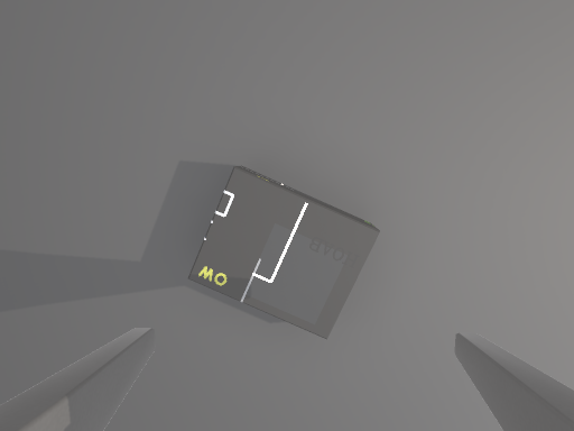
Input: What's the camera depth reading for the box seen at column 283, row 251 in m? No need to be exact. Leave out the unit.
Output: 0.18
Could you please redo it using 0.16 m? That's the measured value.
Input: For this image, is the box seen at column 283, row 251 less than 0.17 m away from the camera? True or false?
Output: True
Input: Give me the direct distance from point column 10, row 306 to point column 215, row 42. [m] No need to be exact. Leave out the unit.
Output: 0.18
